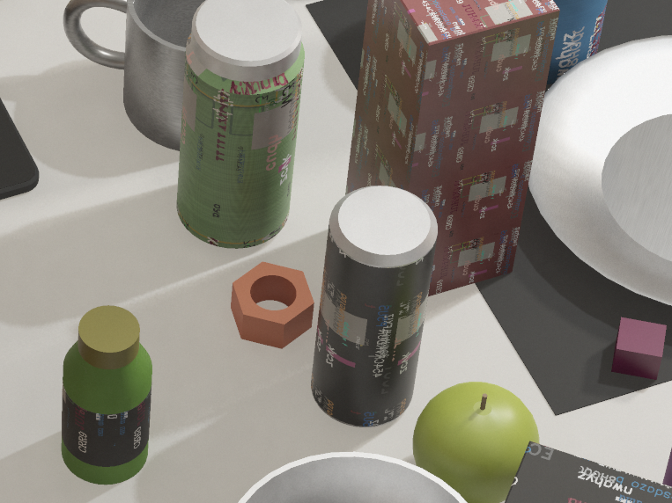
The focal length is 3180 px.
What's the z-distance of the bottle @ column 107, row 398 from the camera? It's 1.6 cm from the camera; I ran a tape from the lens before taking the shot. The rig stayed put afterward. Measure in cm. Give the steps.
1.6 cm can't be right, so I'll go by the picture.
True span ≈ 4.3 cm
Edge pixels: (63, 393), (151, 396)
Span in the image = sqrt((151 - 63)^2 + (396 - 393)^2) = 88 px
Distance from the camera = focal length * true span / span in the image = 3180 * 4.3 / 88 = 155.4 cm
